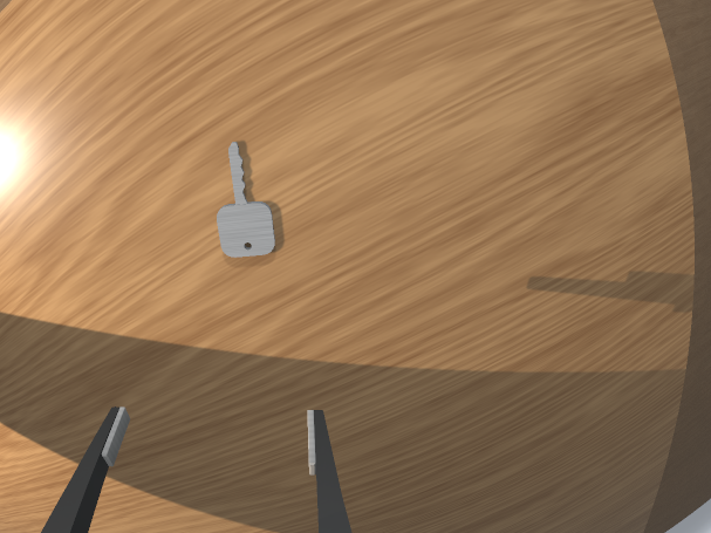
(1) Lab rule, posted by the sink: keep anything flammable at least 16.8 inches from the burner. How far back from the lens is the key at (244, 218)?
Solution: approximately 7.8 inches
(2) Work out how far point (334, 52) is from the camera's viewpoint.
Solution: approximately 6.8 inches
